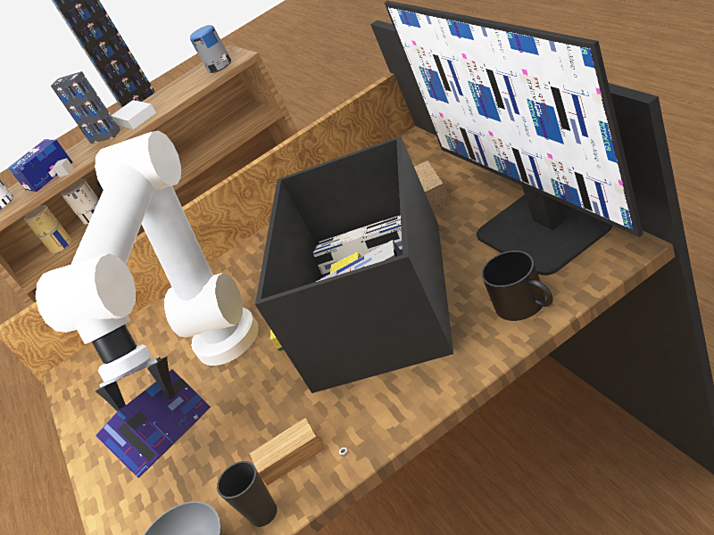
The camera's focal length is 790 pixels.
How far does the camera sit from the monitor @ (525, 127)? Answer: 128.3 centimetres
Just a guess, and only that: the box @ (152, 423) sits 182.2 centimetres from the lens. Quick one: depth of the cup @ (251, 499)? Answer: 115.6 centimetres
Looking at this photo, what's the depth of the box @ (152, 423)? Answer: 123.5 centimetres
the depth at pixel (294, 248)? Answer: 150.4 centimetres
